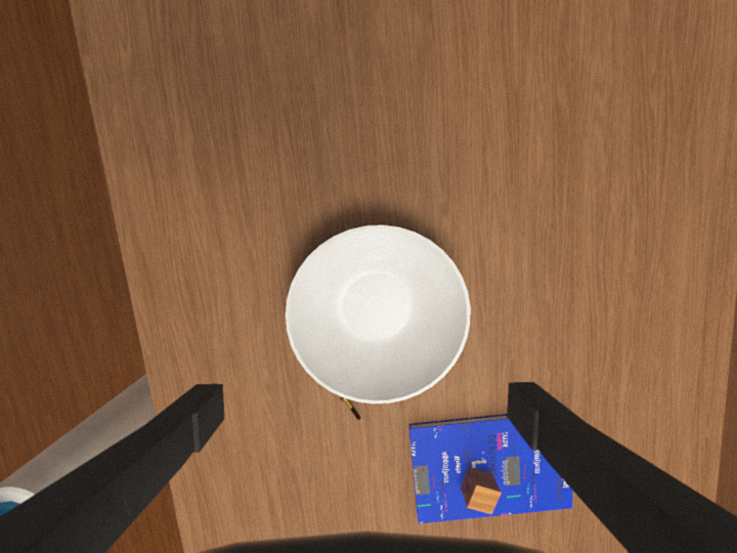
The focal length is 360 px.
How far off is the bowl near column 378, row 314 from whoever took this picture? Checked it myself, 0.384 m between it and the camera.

0.384 m

